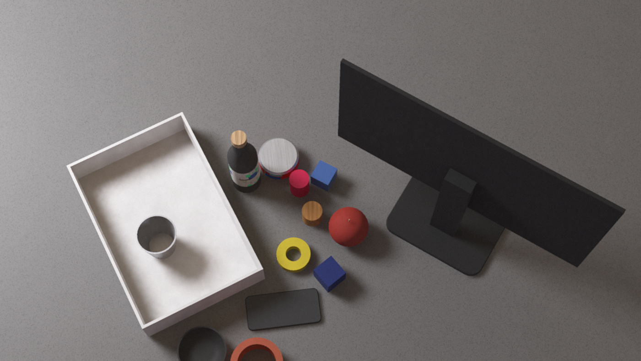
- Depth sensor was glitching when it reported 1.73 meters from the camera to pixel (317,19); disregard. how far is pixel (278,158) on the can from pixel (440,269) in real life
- 0.41 meters
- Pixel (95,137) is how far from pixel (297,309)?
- 0.58 meters
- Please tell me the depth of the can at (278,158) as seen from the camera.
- 2.17 meters
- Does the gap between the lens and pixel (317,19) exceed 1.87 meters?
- Yes
